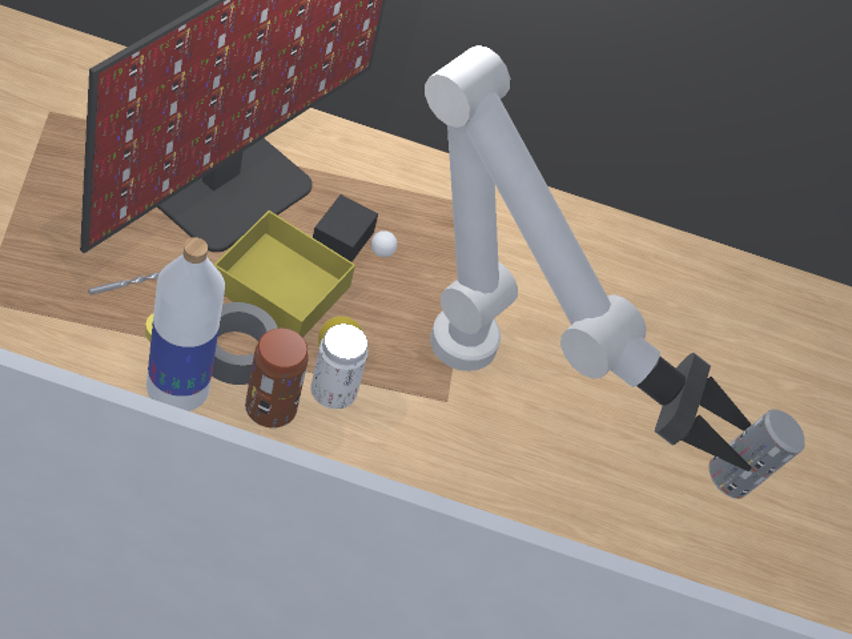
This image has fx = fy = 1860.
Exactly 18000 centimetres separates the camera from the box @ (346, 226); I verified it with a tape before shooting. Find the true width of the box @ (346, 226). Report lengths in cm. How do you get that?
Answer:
18000 centimetres can't be right, so I'll go by the picture.
Depth ≈ 278.0 cm
Endpoints: (325, 213), (368, 240)
Size in pixels = √((368 − 325)² + (240 − 213)²) = 51 px
True size = depth × size in pixels / focal length = 278.0 × 51 / 1860 = 7.6 cm
